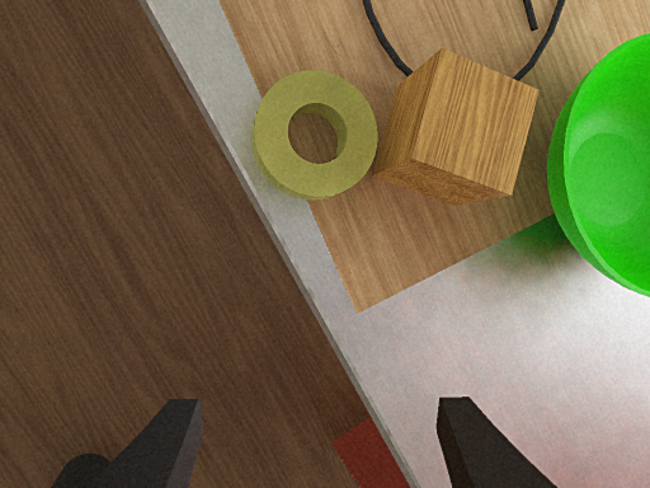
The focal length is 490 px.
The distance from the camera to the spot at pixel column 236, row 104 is 0.27 m.
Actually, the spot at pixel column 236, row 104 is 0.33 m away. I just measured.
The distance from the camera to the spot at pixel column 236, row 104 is 0.33 m.
